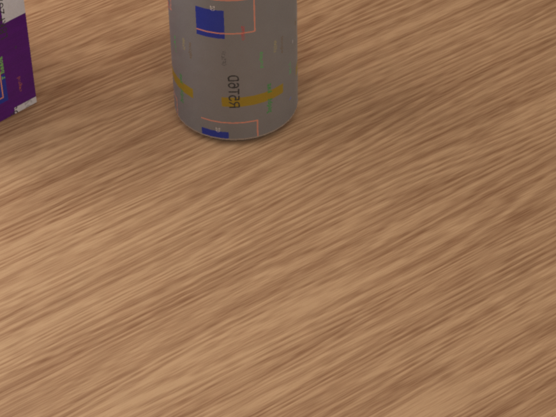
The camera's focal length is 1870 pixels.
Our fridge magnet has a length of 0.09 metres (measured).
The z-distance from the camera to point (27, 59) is 1.11 metres.
